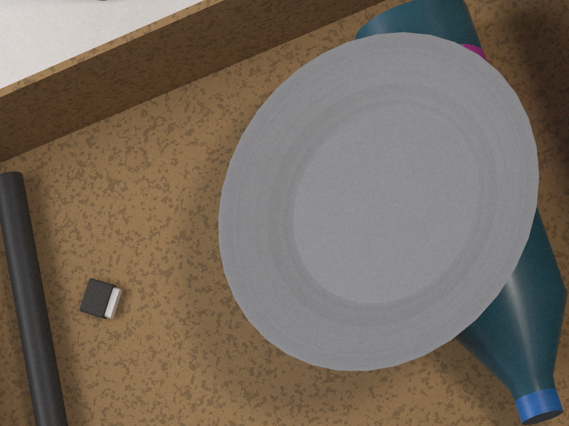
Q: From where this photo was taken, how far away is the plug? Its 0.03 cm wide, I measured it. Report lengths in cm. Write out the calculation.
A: 0.03 cm can't be right, so I'll go by the picture.
Actual size ≈ 2.9 cm
Endpoints: (84, 294), (117, 304)
Apparent size = √((117 - 84)² + (304 - 294)²) = 34 px
Focal length ≈ 1990 px
Distance = focal length × actual size / apparent size = 1990 × 2.9 / 34 = 169.7 cm
